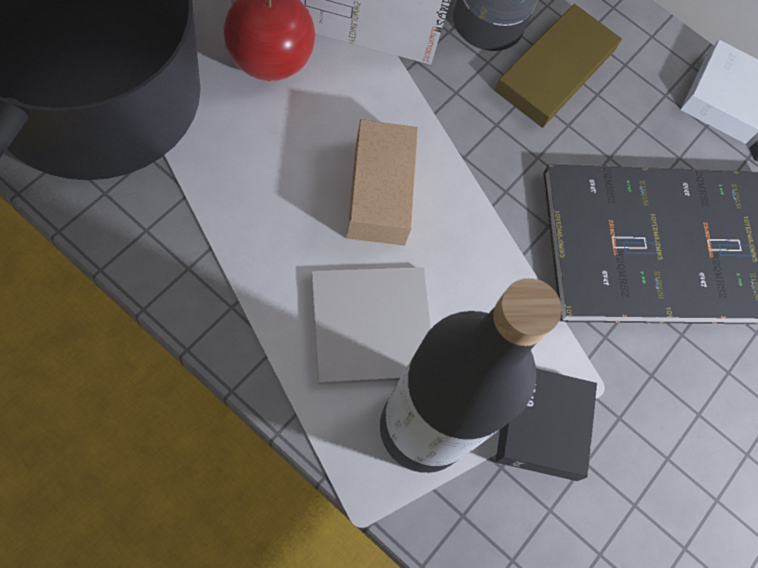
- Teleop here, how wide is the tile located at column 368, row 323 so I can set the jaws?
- 9.8 cm
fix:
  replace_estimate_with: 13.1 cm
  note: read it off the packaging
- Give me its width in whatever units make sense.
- 13.1 cm
